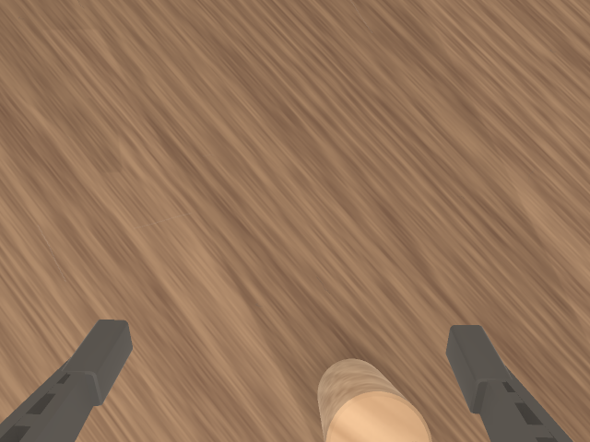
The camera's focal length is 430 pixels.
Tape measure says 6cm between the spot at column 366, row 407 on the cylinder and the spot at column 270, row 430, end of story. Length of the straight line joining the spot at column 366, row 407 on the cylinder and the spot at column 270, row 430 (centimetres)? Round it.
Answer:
6cm
